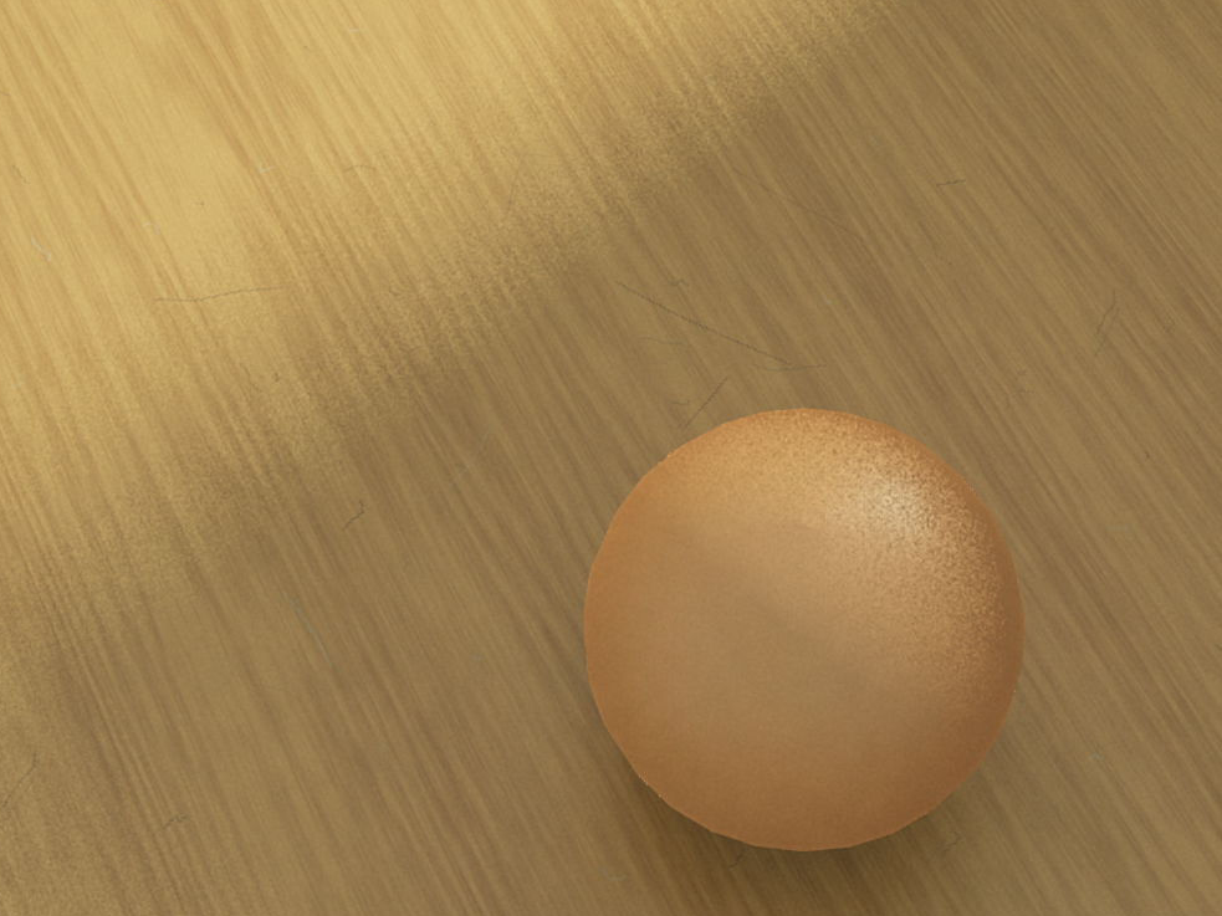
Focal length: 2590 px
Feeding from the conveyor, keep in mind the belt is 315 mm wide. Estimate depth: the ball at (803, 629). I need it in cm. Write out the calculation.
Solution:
Actual size ≈ 5.5 cm
Opposite edges: (647, 473), (959, 784)
Size in the image = √((959 - 647)² + (784 - 473)²) = 441 px
Distance from the camera = focal length × actual size / size in the image = 2590 × 5.5 / 441 = 32.3 cm
